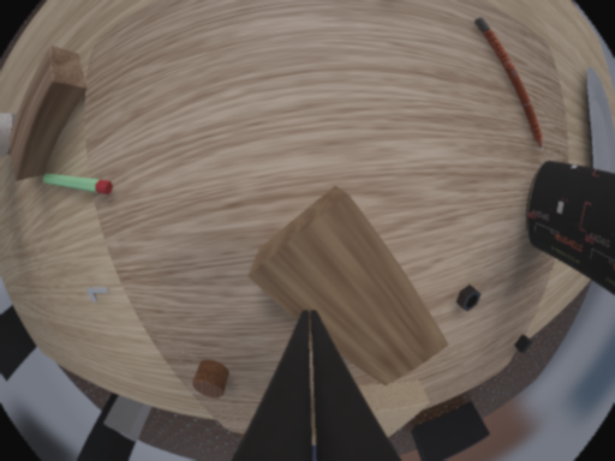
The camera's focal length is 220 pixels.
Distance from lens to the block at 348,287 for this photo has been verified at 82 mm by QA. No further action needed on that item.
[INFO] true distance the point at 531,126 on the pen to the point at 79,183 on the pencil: 303 mm
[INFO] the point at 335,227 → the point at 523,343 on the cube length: 300 mm
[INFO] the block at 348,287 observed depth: 82 mm
